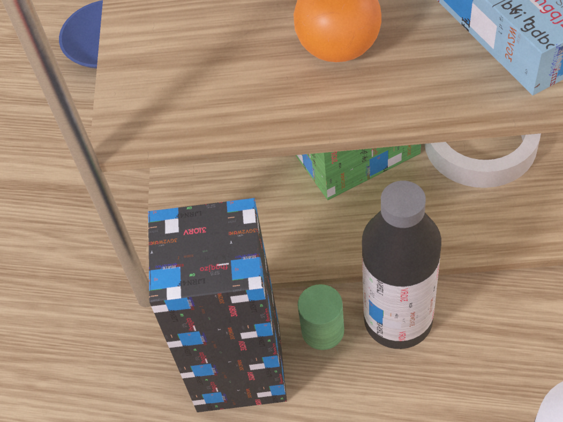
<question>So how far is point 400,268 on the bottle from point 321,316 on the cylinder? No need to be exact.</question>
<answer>10 centimeters.</answer>
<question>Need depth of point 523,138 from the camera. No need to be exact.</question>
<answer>84 centimeters.</answer>
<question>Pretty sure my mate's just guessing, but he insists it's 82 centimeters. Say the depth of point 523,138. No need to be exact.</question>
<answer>84 centimeters.</answer>
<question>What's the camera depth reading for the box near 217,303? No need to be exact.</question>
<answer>59 centimeters.</answer>
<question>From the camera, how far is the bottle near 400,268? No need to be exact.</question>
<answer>65 centimeters.</answer>
